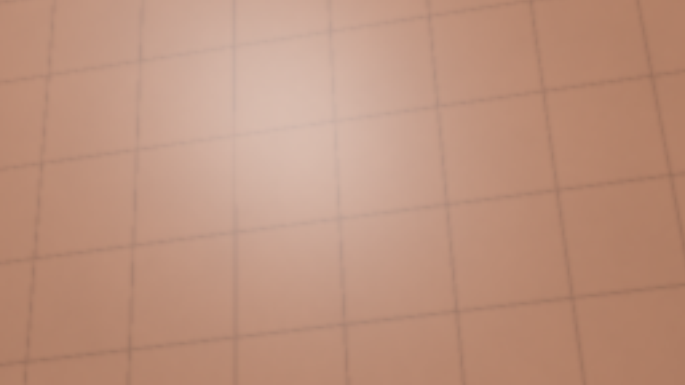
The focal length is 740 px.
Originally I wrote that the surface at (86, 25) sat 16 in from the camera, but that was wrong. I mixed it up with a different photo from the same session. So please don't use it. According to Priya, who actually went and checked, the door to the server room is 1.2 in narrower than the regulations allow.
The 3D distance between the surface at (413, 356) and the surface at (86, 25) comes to 8.3 in.
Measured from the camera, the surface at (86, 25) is 14.1 in away.
